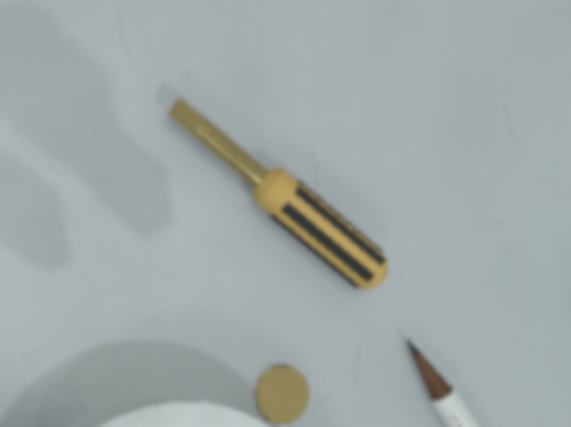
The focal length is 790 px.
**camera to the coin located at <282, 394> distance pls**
~10.4 inches

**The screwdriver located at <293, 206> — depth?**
~10.2 inches

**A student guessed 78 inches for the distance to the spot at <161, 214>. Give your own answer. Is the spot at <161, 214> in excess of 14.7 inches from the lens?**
nope

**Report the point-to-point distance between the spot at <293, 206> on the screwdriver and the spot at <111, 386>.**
~3.2 inches

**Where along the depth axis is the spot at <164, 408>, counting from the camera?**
~8.9 inches

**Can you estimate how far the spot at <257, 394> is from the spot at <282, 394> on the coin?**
~0.4 inches

